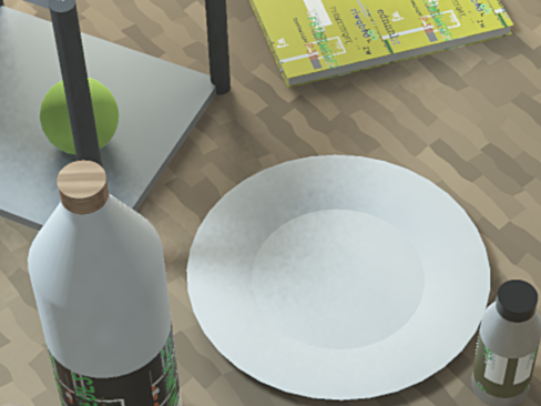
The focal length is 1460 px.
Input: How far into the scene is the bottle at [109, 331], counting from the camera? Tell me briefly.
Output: Around 37.2 inches.
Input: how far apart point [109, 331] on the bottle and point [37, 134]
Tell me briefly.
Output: Estimated: 16.4 inches.
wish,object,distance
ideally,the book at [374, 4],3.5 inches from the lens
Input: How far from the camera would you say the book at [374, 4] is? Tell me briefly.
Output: Around 55.7 inches.
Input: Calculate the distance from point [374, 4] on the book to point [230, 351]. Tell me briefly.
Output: Estimated: 16.6 inches.
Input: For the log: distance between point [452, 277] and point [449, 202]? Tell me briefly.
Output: 3.1 inches or so.
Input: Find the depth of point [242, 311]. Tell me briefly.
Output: 47.1 inches.
